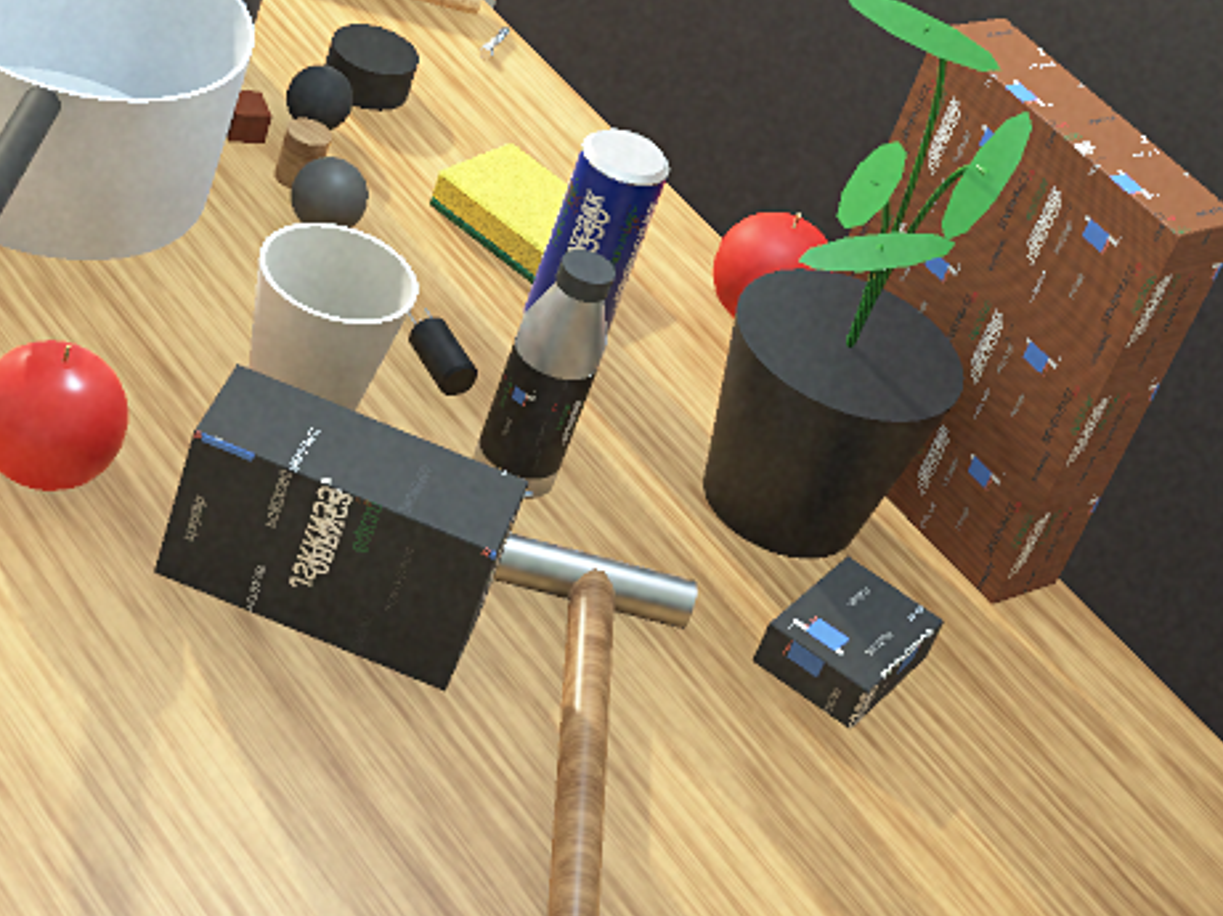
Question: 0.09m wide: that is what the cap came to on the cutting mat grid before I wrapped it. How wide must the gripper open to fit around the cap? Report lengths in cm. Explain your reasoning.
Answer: True span ≈ 9.0 cm (from the question)
Answer: 9.0 cm
